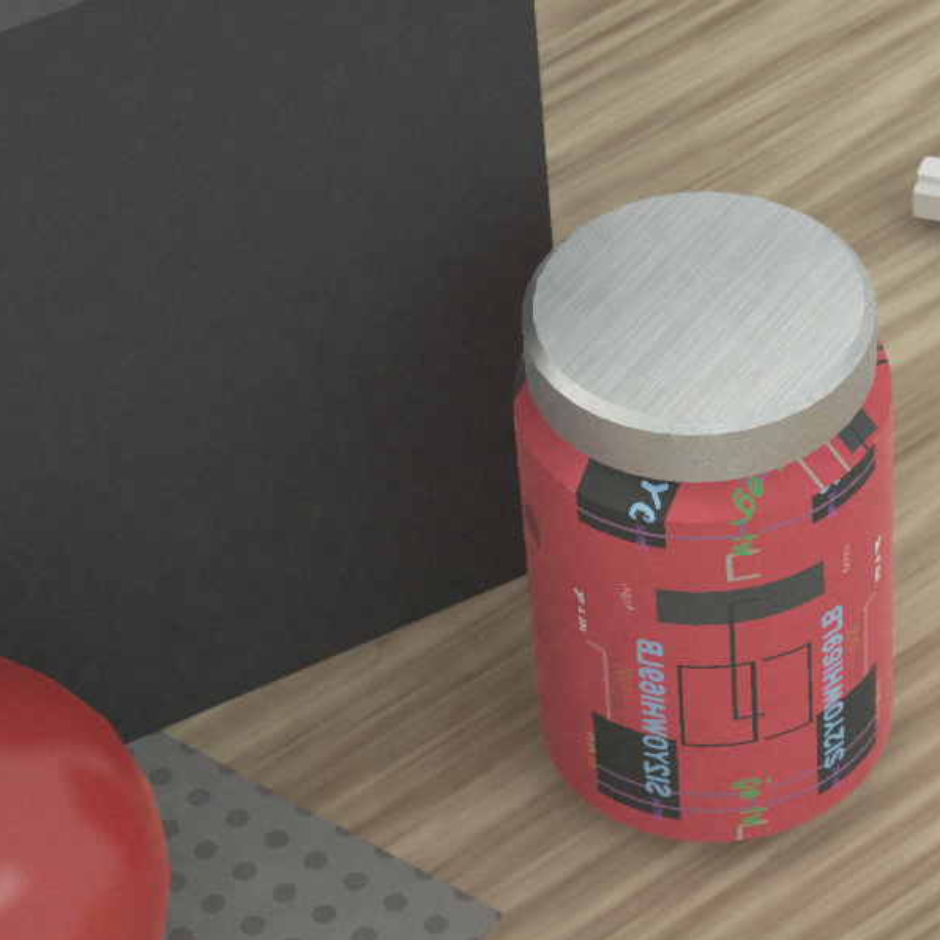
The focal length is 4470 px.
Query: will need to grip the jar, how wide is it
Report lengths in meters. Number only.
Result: 0.064
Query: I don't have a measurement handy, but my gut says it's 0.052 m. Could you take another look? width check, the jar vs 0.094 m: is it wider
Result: No
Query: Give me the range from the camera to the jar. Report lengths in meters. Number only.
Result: 0.747
